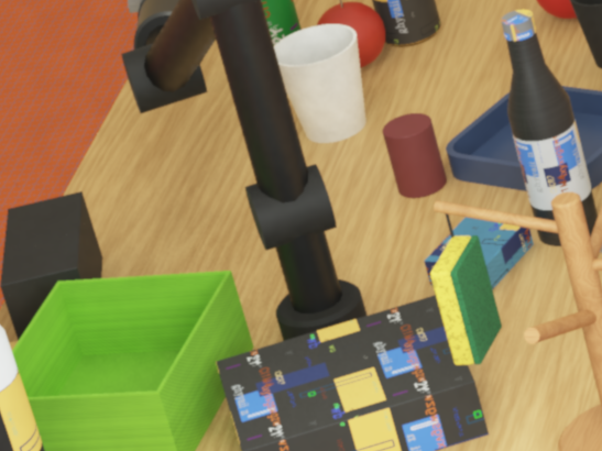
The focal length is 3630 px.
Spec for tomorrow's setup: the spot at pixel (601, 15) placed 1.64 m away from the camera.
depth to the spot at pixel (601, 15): 3.7 m
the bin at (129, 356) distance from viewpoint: 3.46 m
